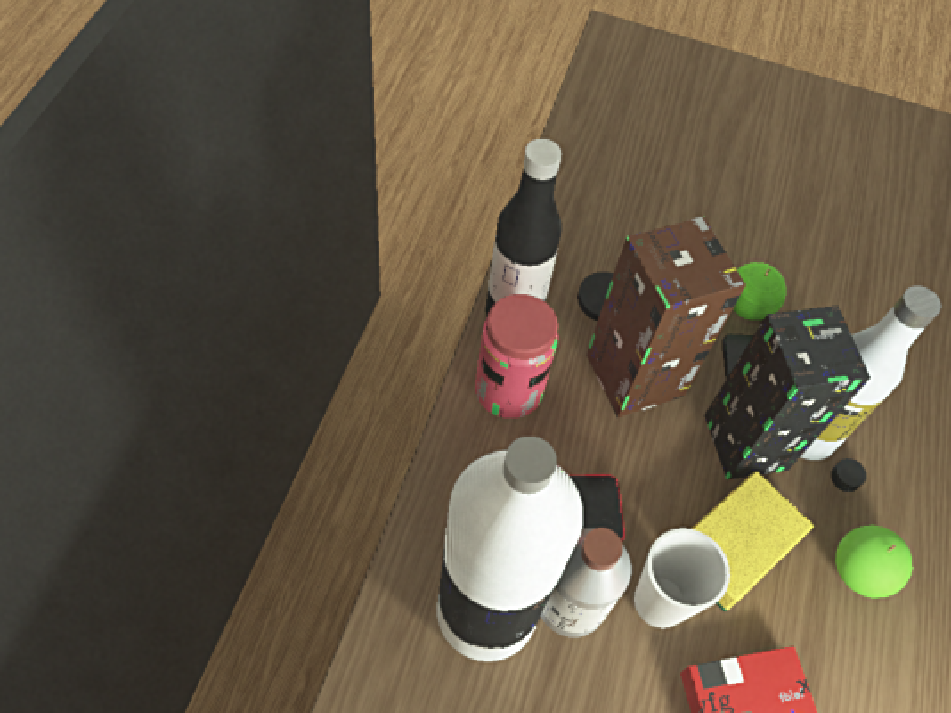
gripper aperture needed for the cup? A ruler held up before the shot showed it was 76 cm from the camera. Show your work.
Depth = 76.0 cm (as stated)
Endpoints: (634, 598), (722, 550)
Span in the image = √((722 - 634)² + (598 - 550)²) = 100 px
Focal length ≈ 900 px
Actual span = depth × span in the image / focal length = 76.0 × 100 / 900 = 8.4 cm
